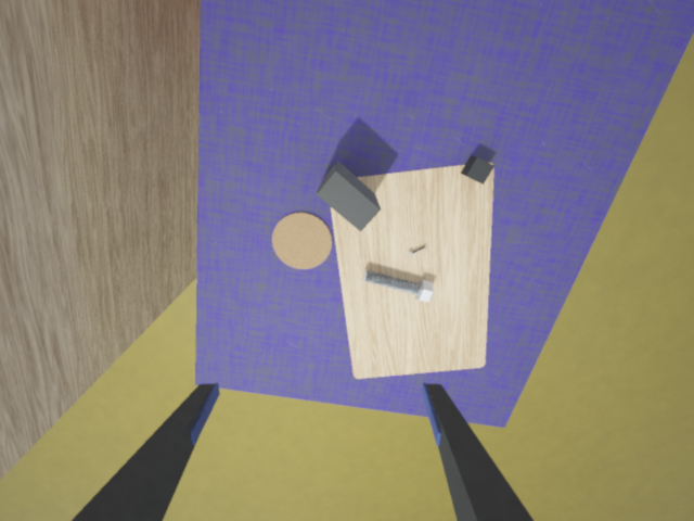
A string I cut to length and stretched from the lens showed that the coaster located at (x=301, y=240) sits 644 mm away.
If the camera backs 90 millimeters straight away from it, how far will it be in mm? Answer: 734 millimeters
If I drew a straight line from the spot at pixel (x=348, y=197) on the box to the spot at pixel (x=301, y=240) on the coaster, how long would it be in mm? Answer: ~182 millimeters
